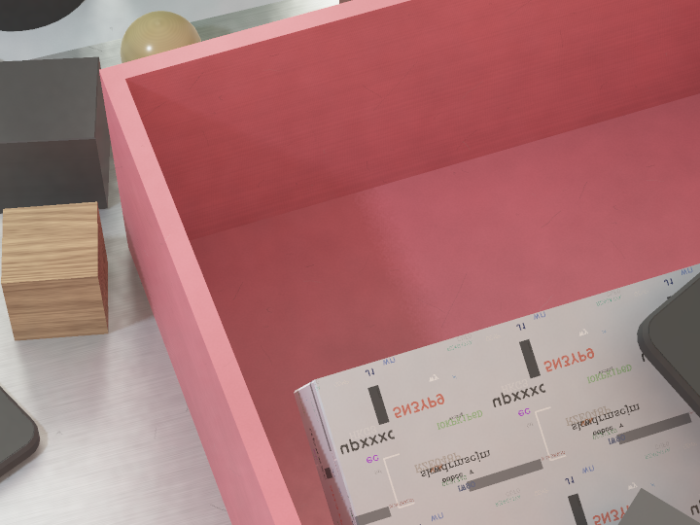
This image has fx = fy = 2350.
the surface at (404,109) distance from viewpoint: 1062 millimetres
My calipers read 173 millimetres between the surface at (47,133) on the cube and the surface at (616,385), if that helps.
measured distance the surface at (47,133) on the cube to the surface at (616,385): 173 millimetres
